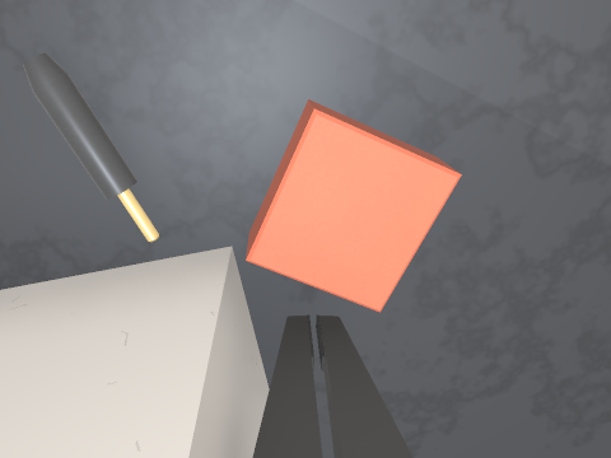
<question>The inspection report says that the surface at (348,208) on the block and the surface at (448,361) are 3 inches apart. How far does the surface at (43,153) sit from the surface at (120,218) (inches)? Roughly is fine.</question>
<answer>1 inch</answer>
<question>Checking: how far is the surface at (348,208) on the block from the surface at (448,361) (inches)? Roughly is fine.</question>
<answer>3 inches</answer>
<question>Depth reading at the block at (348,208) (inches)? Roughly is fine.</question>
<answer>5 inches</answer>
